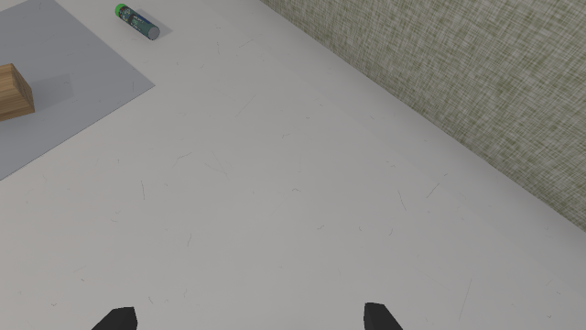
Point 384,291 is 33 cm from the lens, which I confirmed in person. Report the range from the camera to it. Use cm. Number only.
33
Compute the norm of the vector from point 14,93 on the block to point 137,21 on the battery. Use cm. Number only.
17
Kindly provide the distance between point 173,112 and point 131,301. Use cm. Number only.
21
